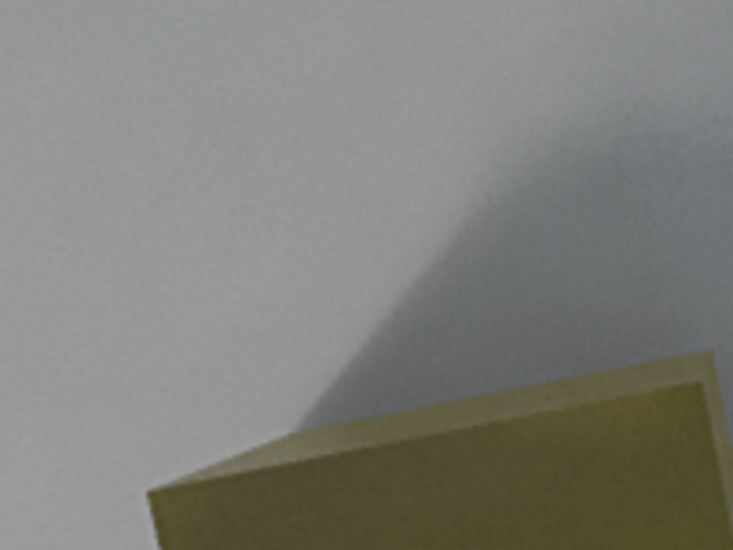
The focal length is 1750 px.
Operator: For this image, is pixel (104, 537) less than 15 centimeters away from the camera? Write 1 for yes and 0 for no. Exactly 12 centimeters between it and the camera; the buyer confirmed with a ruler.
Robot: 1
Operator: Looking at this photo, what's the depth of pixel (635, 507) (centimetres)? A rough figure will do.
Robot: 8 centimeters
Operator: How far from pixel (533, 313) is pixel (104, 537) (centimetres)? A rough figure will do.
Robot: 3 centimeters
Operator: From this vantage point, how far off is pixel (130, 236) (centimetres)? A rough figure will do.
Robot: 12 centimeters
